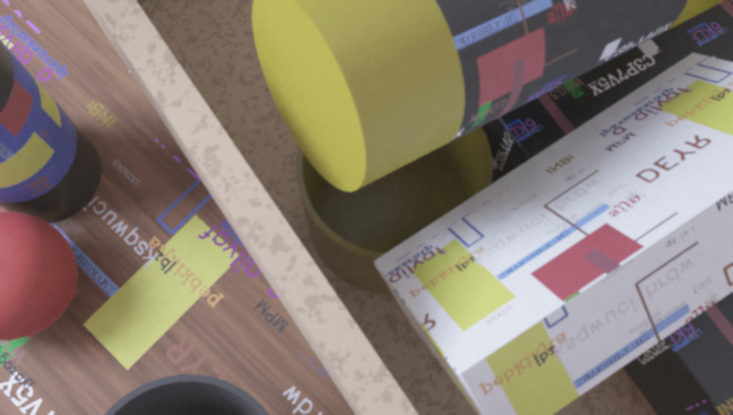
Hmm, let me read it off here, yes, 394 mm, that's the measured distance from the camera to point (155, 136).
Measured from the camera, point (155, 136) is 394 mm away.
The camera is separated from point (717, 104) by 261 mm.
